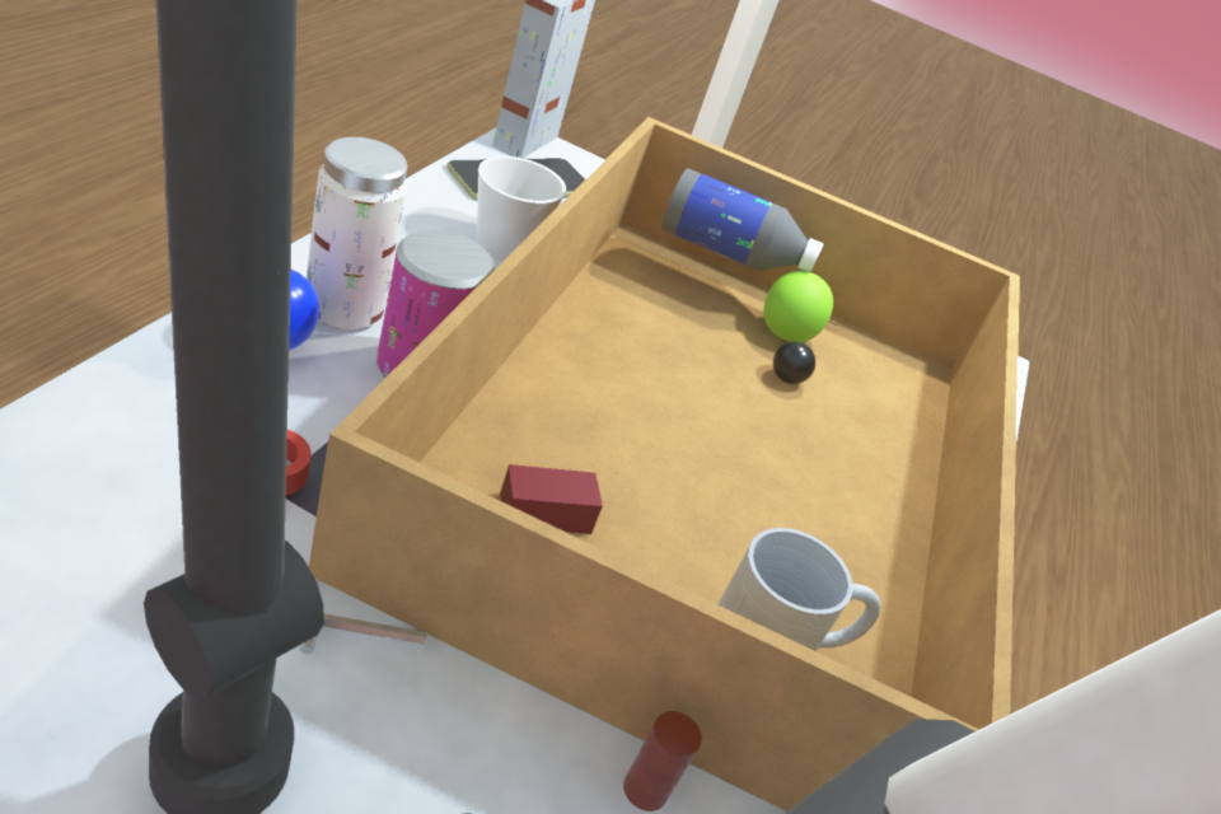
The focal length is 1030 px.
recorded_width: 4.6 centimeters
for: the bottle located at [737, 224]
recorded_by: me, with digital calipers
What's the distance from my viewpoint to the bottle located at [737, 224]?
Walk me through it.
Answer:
Actual span: about 4.6 cm (as stated)
Edge pixels: (731, 259), (756, 198)
Span in the image = sqrt((756 - 731)^2 + (259 - 198)^2) = 66 px
Depth = focal length * actual span / span in the image = 1030 * 4.6 / 66 = 71.8 cm
